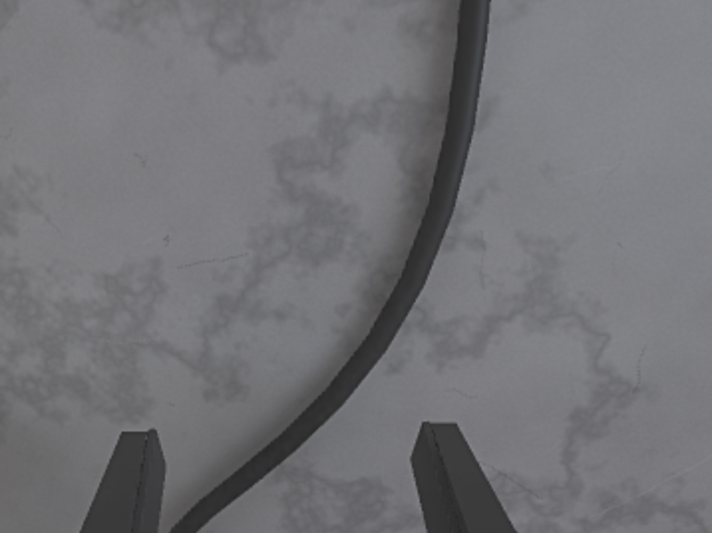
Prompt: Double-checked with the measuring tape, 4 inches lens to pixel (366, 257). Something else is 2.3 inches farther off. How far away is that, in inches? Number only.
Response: 6.3

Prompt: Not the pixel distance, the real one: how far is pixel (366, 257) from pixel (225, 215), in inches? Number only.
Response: 1.1

